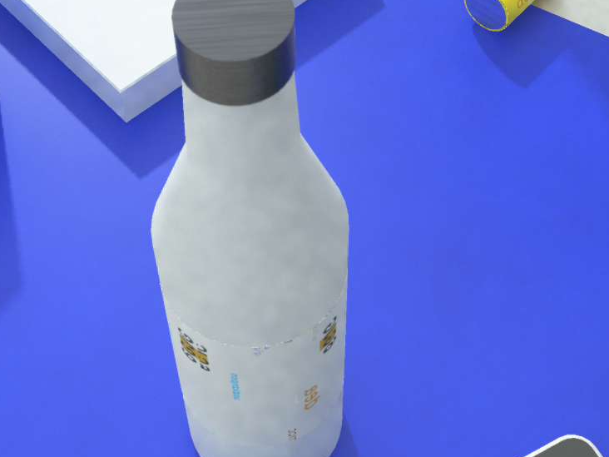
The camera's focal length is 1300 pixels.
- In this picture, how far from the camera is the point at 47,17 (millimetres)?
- 594 mm
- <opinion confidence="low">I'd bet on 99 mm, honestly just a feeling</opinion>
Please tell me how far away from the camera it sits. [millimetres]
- 594 mm
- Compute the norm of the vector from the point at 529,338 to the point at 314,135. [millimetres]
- 135 mm
